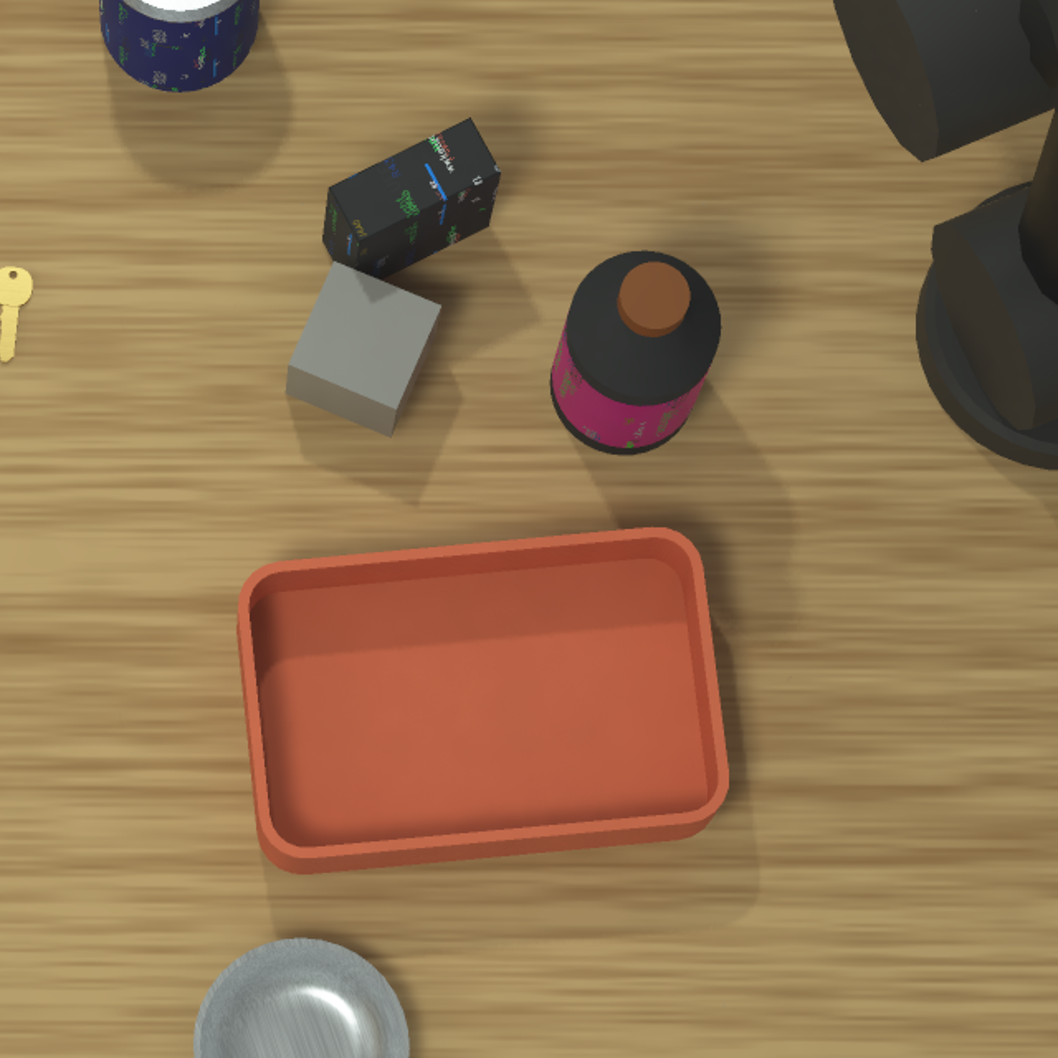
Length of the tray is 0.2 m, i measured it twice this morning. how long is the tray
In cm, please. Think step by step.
True span = 20.0 cm (as stated)
Answer: 20.0 cm
